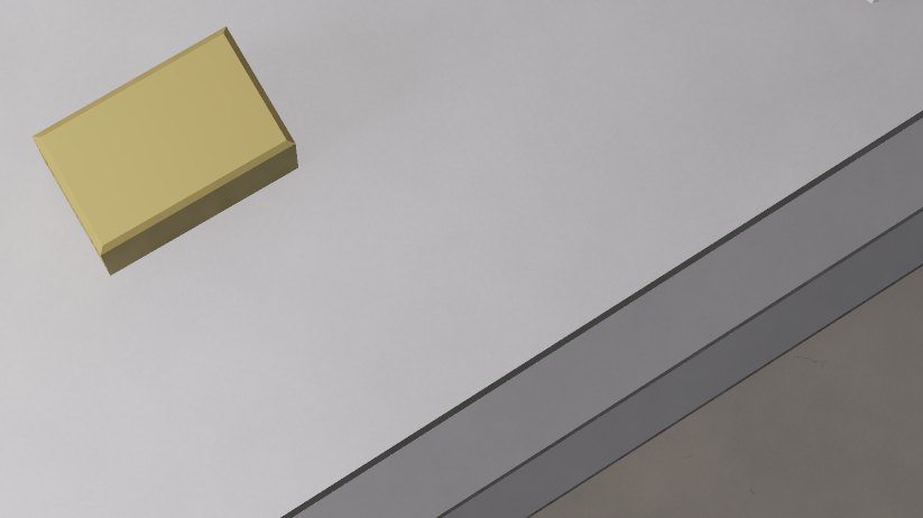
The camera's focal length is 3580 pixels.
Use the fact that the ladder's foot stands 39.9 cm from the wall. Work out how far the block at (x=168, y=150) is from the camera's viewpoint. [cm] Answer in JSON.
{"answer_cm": 71.3}

